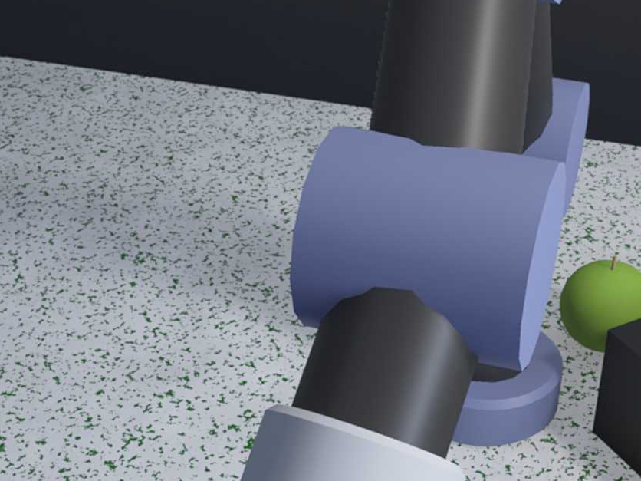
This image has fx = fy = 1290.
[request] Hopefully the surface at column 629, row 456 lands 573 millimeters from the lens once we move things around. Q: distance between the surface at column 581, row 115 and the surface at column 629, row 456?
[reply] Roughly 199 millimeters
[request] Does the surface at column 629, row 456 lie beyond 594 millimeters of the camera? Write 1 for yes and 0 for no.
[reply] 1
